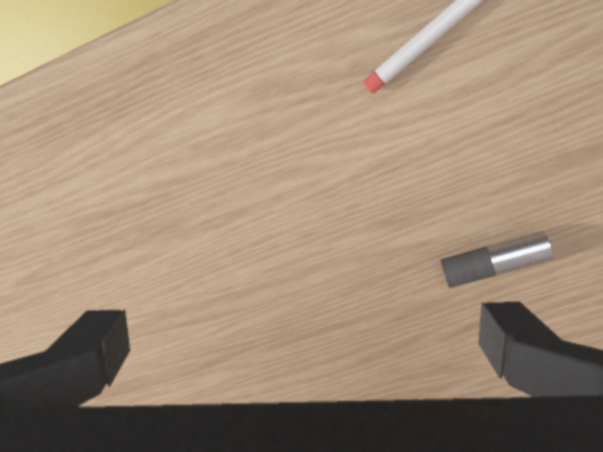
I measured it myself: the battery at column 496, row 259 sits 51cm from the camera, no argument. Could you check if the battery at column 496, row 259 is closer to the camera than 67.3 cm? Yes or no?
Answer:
yes
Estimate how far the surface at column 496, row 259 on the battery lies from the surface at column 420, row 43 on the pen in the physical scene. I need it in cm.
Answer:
roughly 20.1 cm
